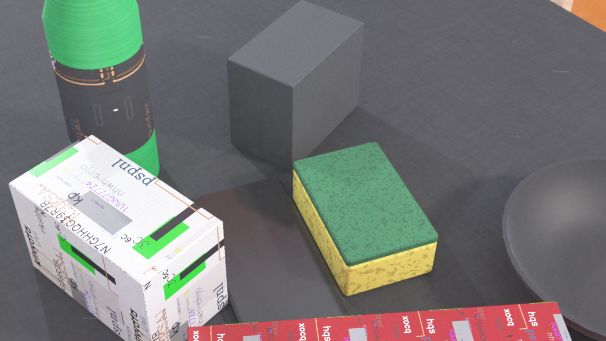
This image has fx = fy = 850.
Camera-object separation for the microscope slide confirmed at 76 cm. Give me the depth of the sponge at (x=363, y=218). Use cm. It's 55.6 cm away.
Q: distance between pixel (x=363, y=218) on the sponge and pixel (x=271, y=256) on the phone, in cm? About 6.7 cm apart.
